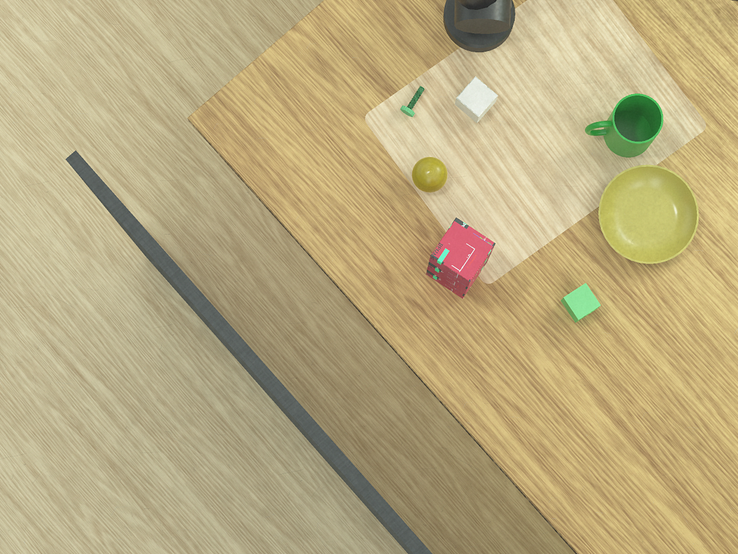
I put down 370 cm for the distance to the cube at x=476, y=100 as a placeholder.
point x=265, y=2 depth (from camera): 368 cm
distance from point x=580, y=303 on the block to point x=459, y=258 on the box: 26 cm
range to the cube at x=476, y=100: 288 cm
